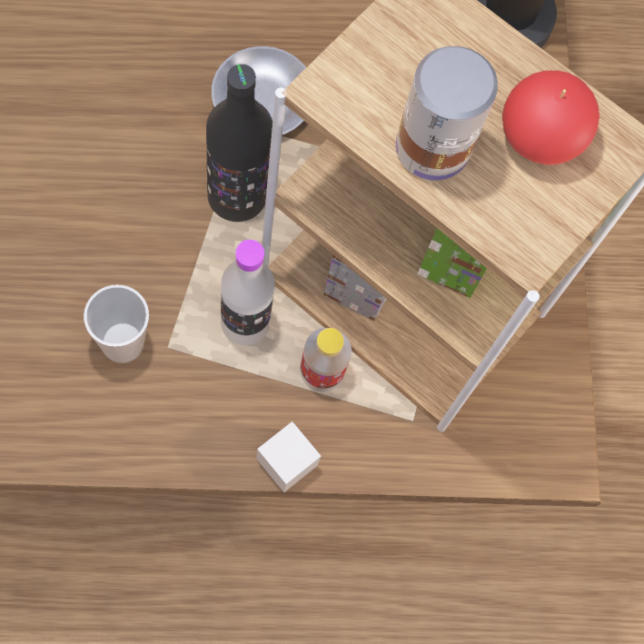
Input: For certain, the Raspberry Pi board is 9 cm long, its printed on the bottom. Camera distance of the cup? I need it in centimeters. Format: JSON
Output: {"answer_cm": 155}
